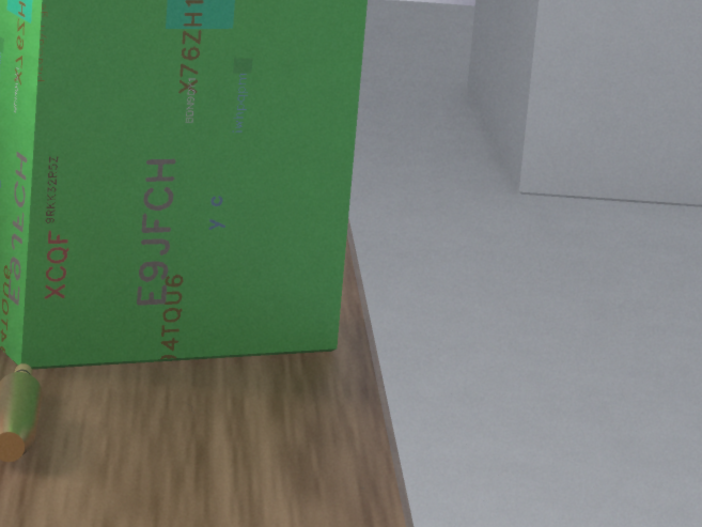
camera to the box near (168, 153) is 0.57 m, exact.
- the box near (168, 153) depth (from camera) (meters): 0.57
